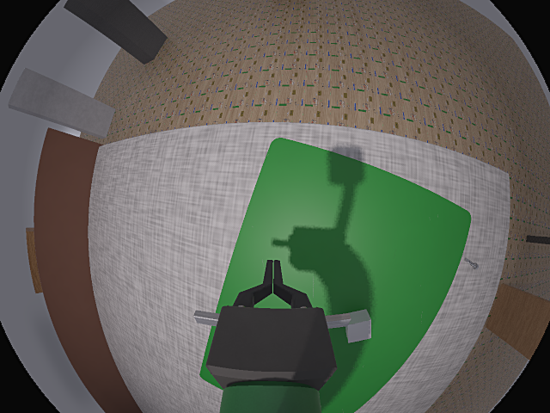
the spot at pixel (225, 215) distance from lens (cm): 29
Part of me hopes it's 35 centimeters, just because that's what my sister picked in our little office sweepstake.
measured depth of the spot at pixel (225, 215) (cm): 29
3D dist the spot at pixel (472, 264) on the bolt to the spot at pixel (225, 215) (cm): 44
